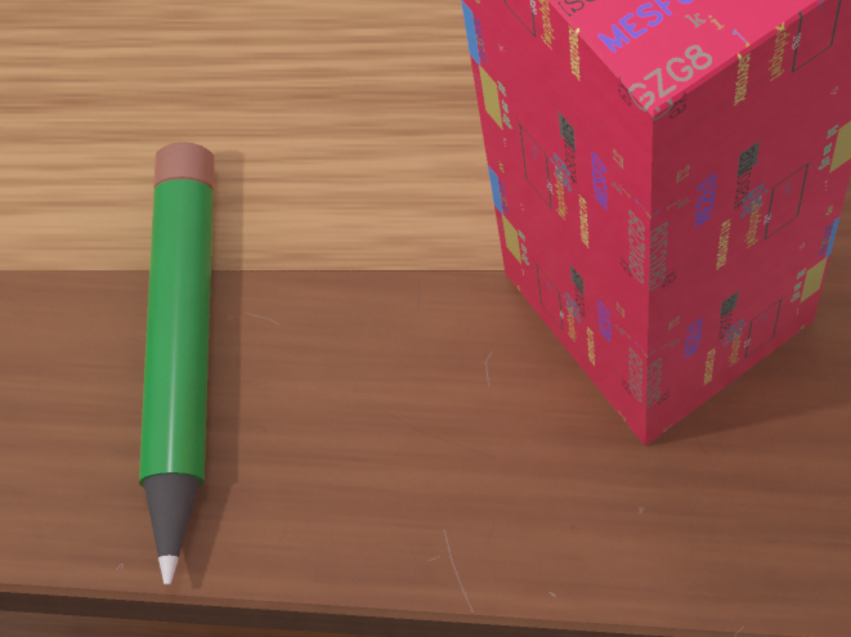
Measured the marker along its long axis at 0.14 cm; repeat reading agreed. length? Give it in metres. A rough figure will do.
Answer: About 0.14 m, going by the photo. Is 0.14 cm a typo?
